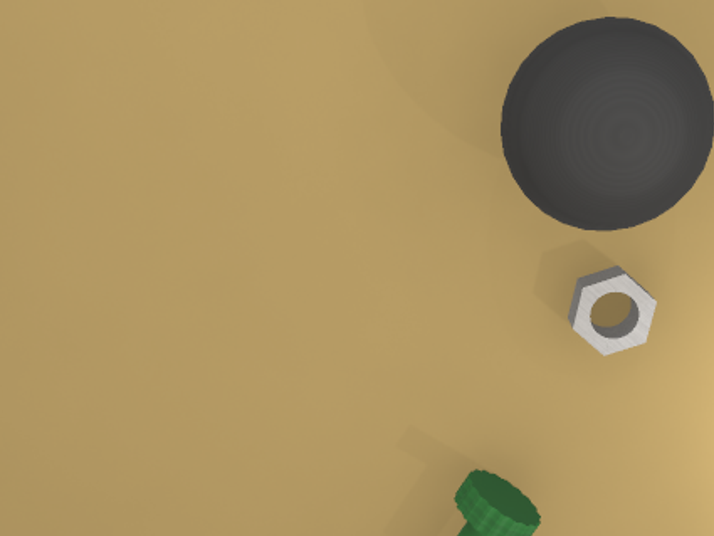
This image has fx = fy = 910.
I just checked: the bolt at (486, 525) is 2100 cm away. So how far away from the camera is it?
About 19.4 cm, going by the photo. Is 2100 cm a typo?
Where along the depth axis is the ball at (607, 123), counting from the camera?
15.2 cm
